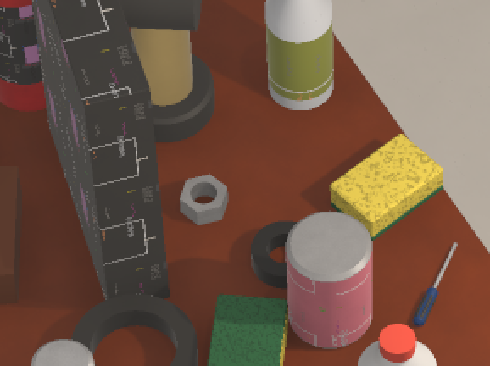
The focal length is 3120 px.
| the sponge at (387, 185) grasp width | 0.06 m |
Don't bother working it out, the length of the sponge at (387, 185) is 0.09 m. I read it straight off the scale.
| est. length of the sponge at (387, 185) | 0.09 m |
